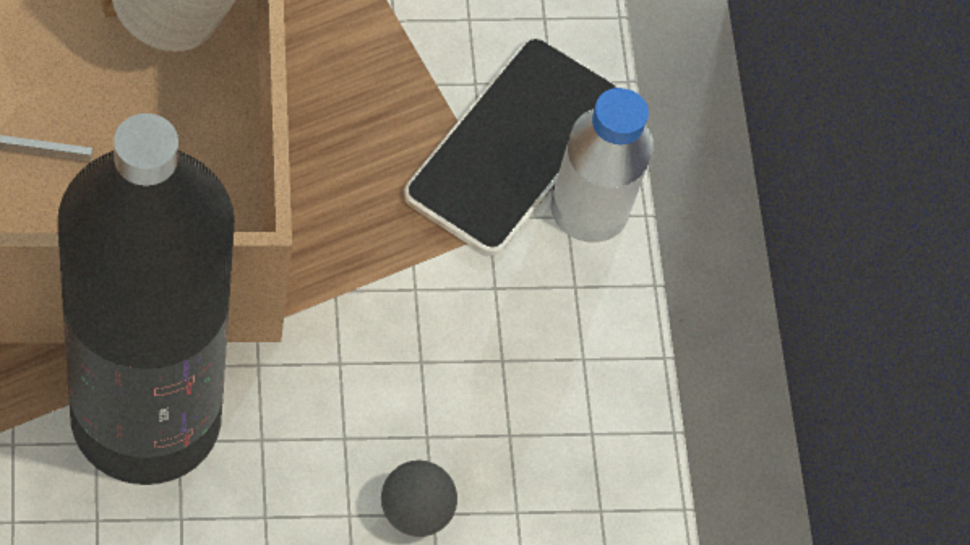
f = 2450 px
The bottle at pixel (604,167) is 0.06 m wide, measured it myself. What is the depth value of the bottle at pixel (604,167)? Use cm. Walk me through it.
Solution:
Real span: about 6.0 cm (your figure)
Edges: (564, 151), (643, 177)
Span in the image = sqrt((643 - 564)^2 + (177 - 151)^2) = 83 px
Distance = focal length * real span / span in the image = 2450 * 6.0 / 83 = 177.1 cm
